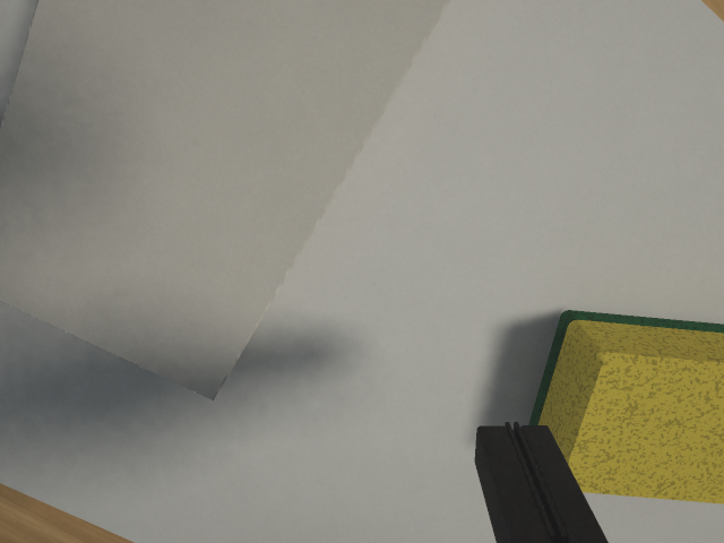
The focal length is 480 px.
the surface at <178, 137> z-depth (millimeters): 127
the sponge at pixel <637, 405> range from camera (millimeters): 148
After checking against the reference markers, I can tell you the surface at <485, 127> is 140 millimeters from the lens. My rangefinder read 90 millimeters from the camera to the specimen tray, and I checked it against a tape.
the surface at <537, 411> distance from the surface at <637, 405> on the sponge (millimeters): 38
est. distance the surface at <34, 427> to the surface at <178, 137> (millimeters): 140
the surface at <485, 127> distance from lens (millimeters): 140
